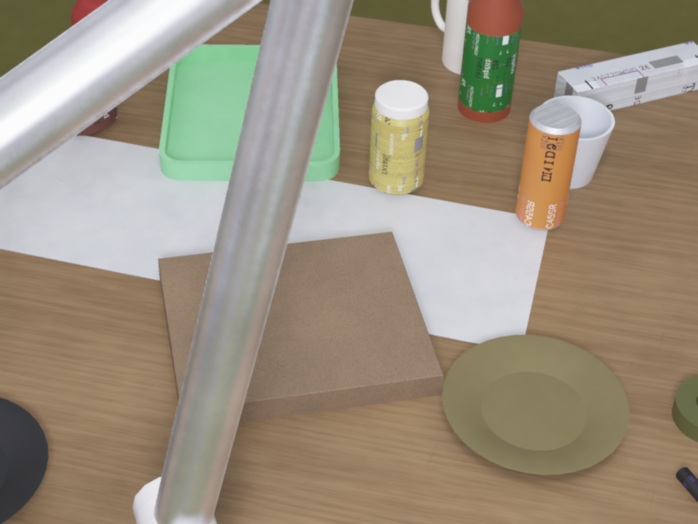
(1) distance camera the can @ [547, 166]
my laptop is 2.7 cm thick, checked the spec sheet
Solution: Approximately 133.6 cm
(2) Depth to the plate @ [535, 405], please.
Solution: Approximately 120.6 cm
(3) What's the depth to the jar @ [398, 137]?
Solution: Approximately 137.6 cm
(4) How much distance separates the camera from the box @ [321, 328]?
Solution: Approximately 123.8 cm
